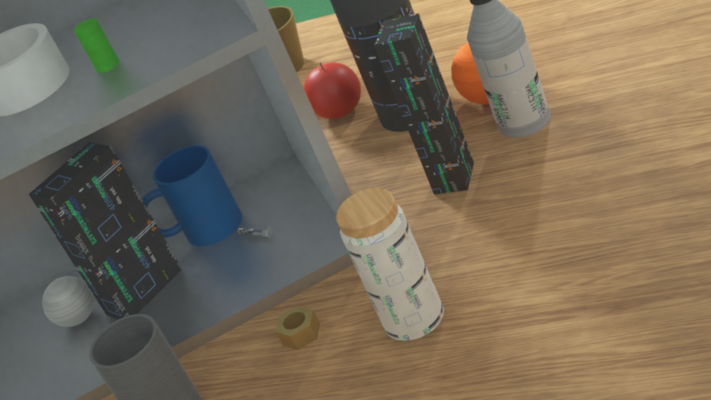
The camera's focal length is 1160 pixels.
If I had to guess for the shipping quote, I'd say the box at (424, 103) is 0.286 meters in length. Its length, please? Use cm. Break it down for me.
Depth ≈ 125.7 cm
Opposite edges: (392, 19), (456, 191)
Apparent size = √((456 − 392)² + (191 − 19)²) = 184 px
Physical size = depth × apparent size ÷ focal length = 125.7 × 184 ÷ 1160 = 19.9 cm
